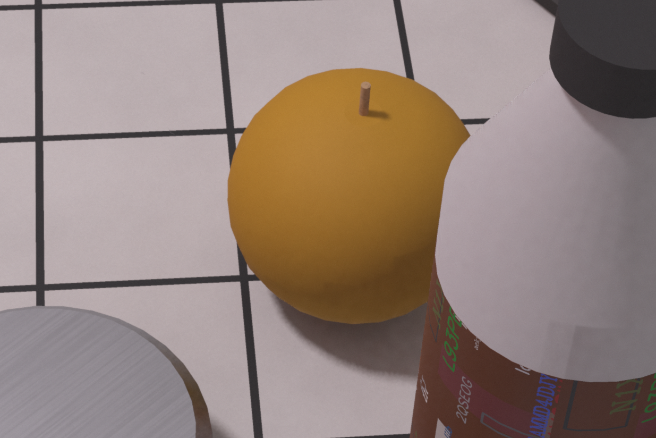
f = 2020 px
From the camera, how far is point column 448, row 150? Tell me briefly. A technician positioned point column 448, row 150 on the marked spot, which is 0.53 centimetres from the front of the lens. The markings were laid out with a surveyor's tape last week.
About 52.6 centimetres, going by the photo. Is 0.53 centimetres a typo?
